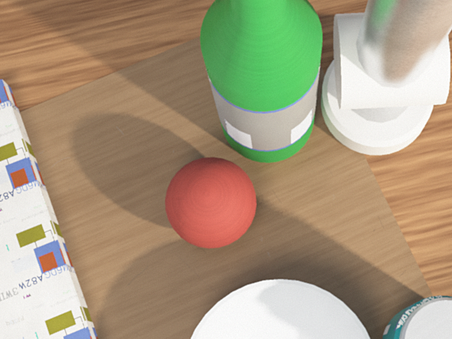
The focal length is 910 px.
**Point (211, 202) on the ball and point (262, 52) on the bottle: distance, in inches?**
6.7 inches

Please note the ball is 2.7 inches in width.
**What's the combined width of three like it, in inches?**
8.1 inches

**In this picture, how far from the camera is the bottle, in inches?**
21 inches

